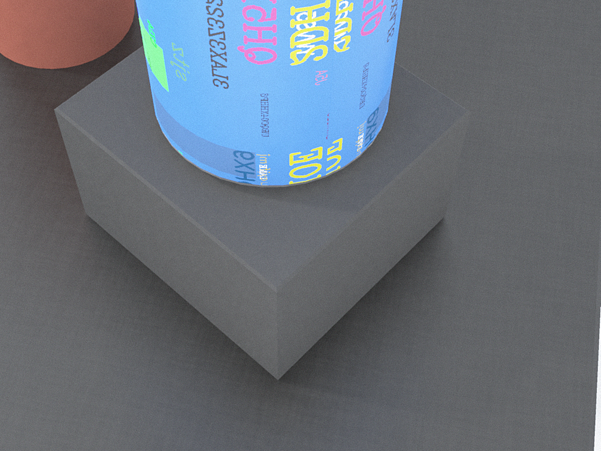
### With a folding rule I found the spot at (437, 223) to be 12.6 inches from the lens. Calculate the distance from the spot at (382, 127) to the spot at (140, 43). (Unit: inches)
5.1

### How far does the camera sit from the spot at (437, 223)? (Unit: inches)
12.6

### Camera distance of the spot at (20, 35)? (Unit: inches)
13.4

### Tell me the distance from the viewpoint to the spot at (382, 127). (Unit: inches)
10.8

